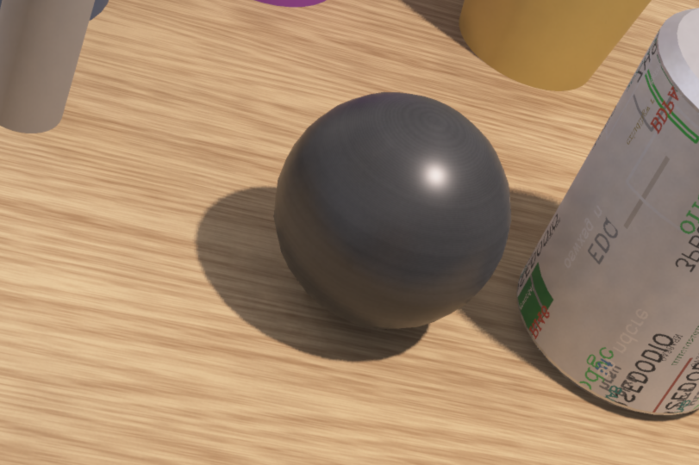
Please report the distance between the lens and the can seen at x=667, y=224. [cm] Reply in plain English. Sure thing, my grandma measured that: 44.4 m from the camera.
I think there's been a mix-up: it looks like 44.4 cm, not 44.4 m.
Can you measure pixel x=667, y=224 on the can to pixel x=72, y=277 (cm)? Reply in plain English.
I'd say 17 cm.
